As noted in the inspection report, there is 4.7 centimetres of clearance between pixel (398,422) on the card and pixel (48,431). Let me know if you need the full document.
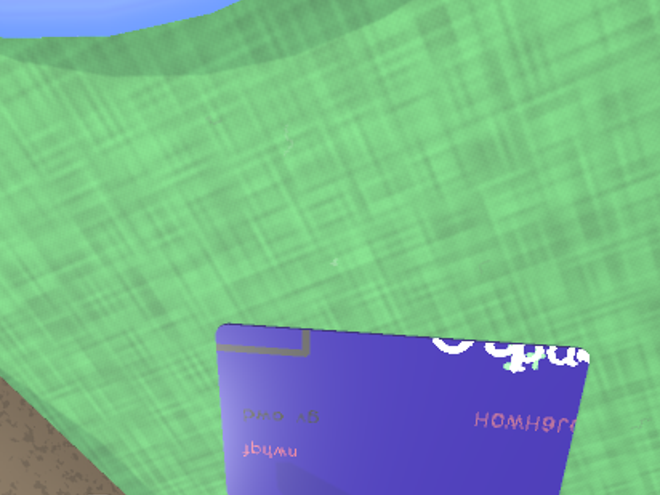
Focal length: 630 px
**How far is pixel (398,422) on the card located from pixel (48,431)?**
4.7 centimetres

